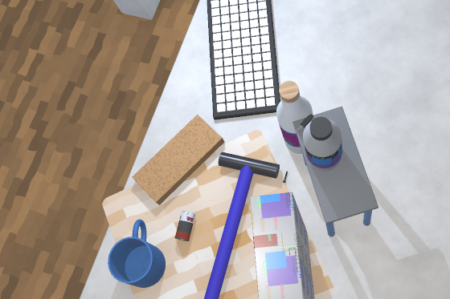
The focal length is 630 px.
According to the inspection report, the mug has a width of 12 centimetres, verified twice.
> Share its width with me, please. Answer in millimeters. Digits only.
120
